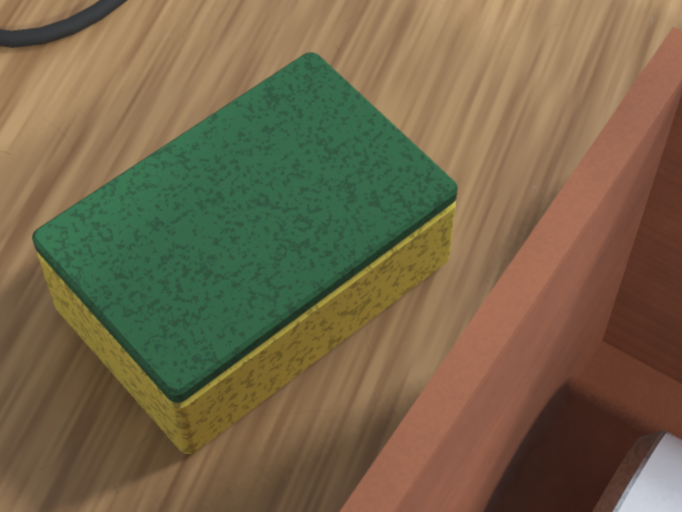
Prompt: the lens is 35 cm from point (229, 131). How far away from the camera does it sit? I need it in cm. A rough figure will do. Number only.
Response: 35

